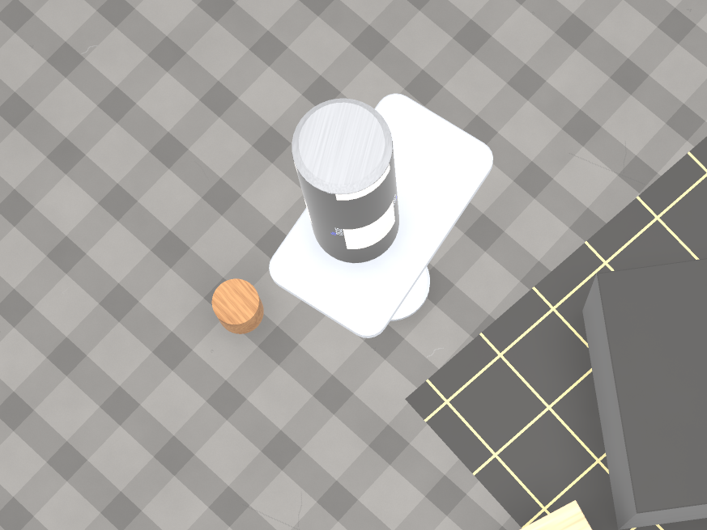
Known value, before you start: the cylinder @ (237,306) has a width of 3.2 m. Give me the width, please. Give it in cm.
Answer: I think there's been a mix-up: it looks like 3.2cm, not 3.2 m.
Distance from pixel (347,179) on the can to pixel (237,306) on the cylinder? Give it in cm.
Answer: ~28.2cm
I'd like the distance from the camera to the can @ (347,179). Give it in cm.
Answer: 75.4cm, roughly.
